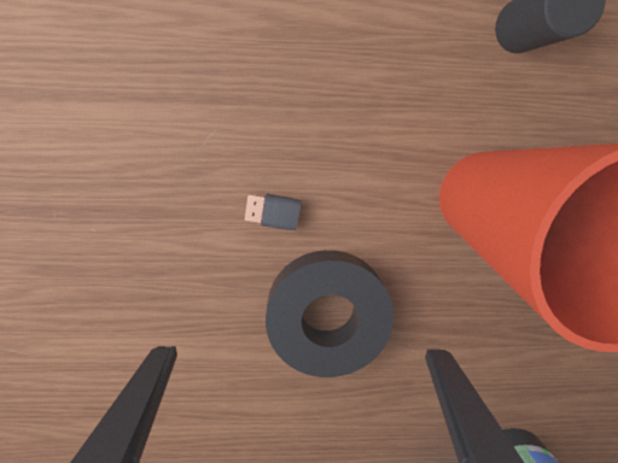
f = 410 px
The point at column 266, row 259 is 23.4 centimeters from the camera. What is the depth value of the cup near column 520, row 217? 13.5 centimeters
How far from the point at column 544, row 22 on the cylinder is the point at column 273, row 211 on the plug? 14.8 centimeters
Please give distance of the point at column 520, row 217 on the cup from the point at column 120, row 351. 22.7 centimeters
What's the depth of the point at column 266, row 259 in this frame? 23.4 centimeters
